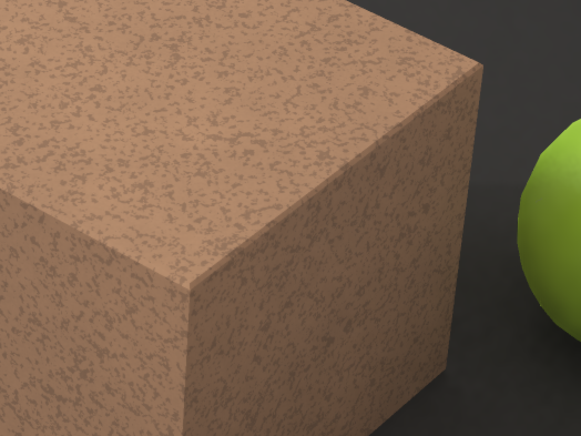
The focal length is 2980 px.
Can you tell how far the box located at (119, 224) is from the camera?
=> About 60 cm.
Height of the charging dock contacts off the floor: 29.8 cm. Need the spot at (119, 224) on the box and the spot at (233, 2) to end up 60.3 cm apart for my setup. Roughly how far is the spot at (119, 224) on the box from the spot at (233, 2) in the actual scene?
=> About 8.5 cm.
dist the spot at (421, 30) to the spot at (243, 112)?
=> About 19.6 cm.
